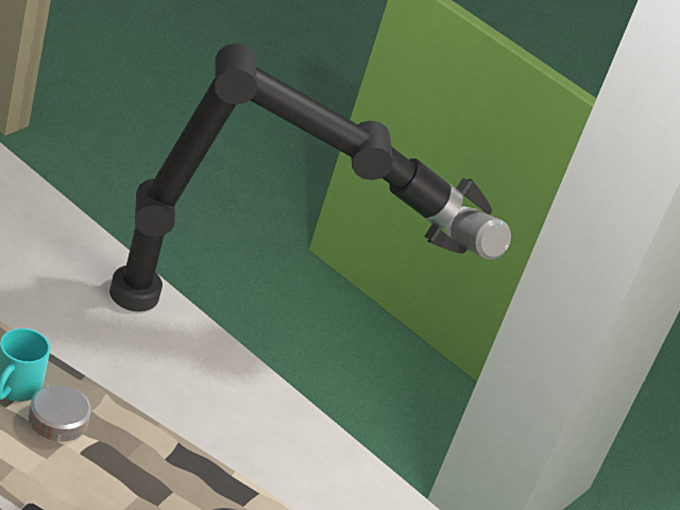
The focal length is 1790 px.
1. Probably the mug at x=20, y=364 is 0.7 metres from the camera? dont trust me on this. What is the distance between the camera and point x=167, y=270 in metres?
4.2
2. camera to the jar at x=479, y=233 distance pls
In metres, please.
2.7
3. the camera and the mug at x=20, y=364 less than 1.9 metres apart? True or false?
False
